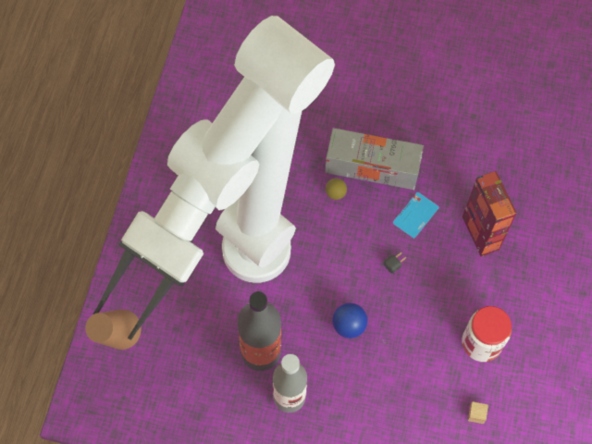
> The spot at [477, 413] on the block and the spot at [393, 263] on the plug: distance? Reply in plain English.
Straight-line distance, the spot at [477, 413] on the block to the spot at [393, 263] on the plug: 0.33 m.
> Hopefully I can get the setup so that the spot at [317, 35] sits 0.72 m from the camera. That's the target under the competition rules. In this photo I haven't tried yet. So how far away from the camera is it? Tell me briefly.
The spot at [317, 35] is at a depth of 2.51 m.
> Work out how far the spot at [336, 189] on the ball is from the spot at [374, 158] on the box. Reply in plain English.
Straight-line distance, the spot at [336, 189] on the ball to the spot at [374, 158] on the box: 0.1 m.
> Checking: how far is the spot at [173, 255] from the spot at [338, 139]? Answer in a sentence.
A string stretched from the spot at [173, 255] to the spot at [338, 139] would measure 0.56 m.
